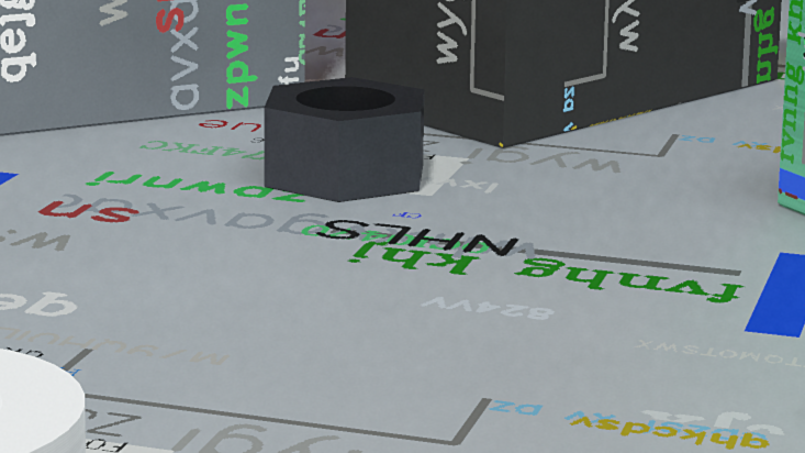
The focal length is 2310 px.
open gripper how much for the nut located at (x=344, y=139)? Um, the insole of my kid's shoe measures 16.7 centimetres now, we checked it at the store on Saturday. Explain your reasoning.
Depth ≈ 56.6 cm
Edges: (264, 139), (423, 139)
Apparent span = 423 - 264 = 159 px
Real span = depth * apparent span / focal length = 56.6 * 159 / 2310 = 3.9 cm
